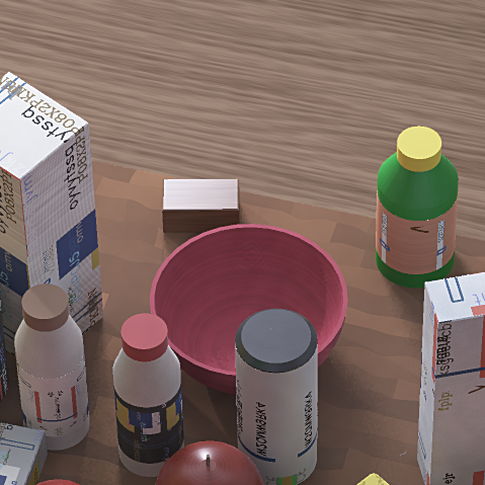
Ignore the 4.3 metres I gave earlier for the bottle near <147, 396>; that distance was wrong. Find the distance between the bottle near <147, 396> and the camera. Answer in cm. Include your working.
Actual size ≈ 4.4 cm
Opposite edges: (114, 396), (181, 393)
Size in pixels = √((181 − 114)² + (396 − 393)²) = 67 px
Focal length ≈ 3350 px
Distance from the camera = focal length × actual size / size in pixels = 3350 × 4.4 / 67 = 220.0 cm
